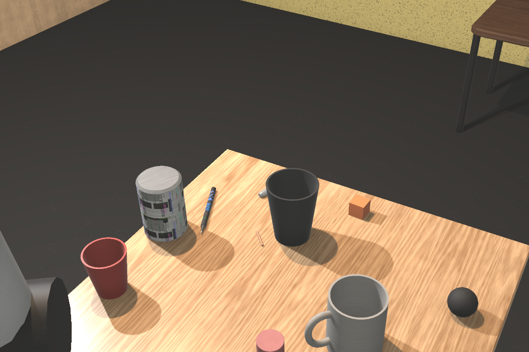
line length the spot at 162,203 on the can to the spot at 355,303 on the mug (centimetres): 34.1
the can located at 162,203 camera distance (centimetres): 102.1
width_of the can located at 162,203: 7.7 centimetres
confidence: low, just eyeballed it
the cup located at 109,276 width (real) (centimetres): 5.9
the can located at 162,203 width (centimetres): 7.2
